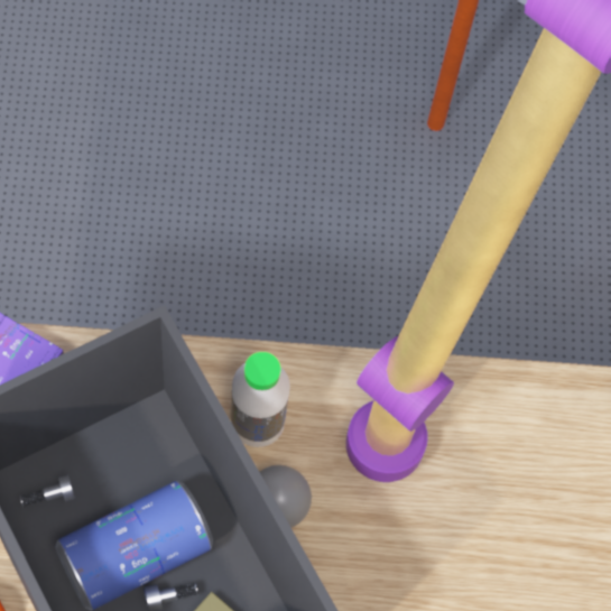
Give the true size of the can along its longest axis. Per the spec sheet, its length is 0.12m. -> 0.12m, going by the figure you gave.
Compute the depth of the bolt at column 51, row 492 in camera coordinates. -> The camera is 1.37m from the bolt at column 51, row 492.
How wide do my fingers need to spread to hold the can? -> 0.06m
